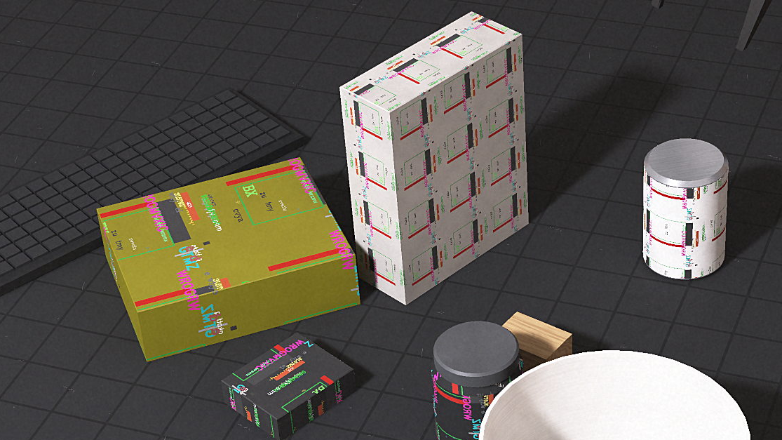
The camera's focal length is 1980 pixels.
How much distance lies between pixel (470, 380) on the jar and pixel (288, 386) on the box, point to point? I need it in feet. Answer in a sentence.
The straight-line distance between pixel (470, 380) on the jar and pixel (288, 386) on the box is 0.6 ft.
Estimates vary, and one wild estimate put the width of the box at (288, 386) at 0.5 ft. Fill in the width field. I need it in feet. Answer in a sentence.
The width of the box at (288, 386) is 0.3 ft.
